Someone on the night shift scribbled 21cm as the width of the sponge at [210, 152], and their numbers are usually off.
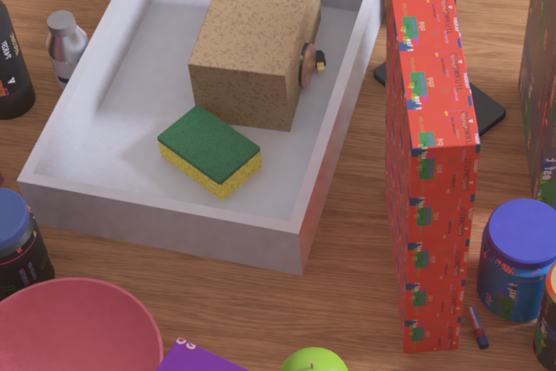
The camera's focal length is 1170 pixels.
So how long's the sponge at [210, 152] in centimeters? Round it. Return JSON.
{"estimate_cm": 10}

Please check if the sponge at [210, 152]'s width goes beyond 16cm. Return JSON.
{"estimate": false}

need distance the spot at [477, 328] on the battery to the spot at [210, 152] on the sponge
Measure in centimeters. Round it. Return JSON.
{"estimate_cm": 35}

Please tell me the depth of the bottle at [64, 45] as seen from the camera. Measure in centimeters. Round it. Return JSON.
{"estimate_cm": 131}

